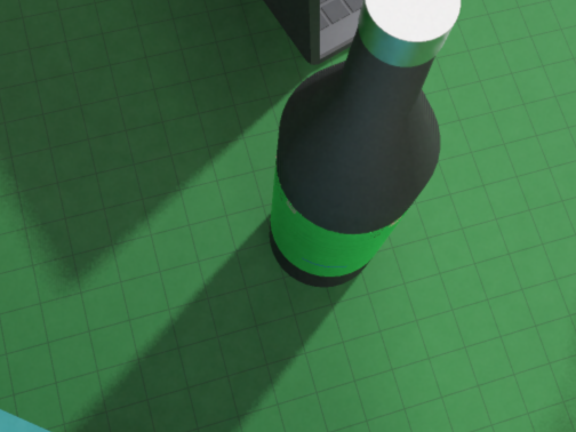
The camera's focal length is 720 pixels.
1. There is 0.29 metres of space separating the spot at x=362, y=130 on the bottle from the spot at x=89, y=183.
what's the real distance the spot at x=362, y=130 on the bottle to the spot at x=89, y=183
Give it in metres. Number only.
0.29
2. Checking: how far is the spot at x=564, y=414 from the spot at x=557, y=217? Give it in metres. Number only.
0.141
